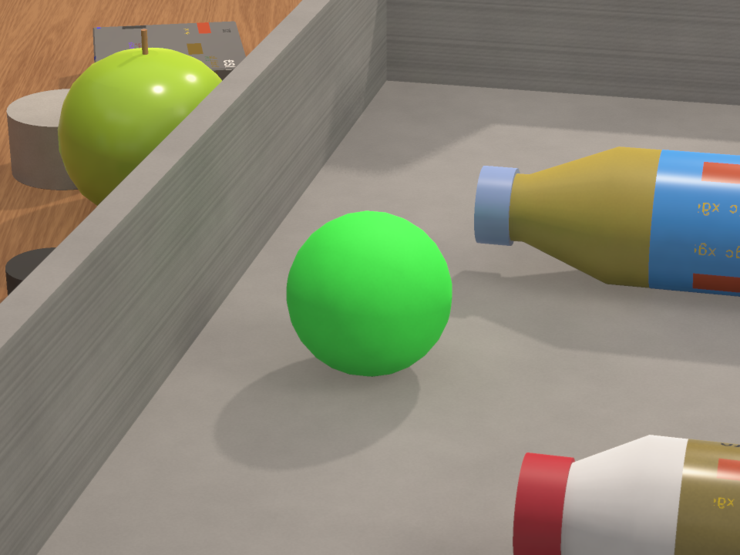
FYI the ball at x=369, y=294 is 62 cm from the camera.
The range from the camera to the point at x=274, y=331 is 69 cm.
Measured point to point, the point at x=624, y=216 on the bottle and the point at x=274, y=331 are 14 cm apart.
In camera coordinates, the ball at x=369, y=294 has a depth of 62 cm.
